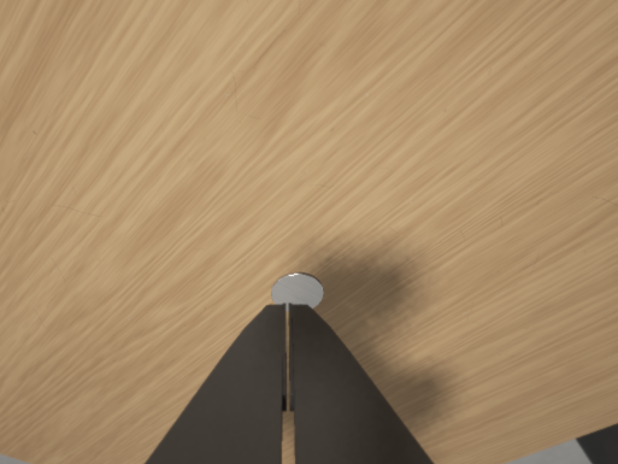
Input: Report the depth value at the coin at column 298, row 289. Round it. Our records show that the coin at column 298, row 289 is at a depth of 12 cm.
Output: The camera is separated from the coin at column 298, row 289 by 12 cm.
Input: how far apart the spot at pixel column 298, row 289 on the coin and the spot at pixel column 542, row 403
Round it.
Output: A straight line from the spot at pixel column 298, row 289 on the coin to the spot at pixel column 542, row 403 would be 14 cm long.
